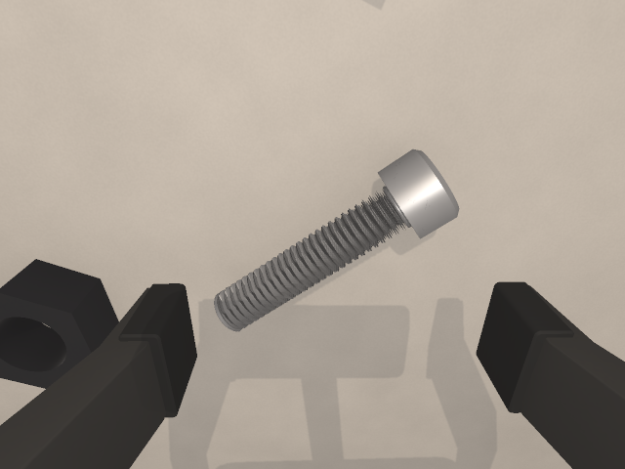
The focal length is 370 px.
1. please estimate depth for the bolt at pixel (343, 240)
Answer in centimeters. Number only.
11.6
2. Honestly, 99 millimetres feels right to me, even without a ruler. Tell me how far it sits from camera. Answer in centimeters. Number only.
11.6
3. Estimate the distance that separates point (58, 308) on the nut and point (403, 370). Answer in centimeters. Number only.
13.8
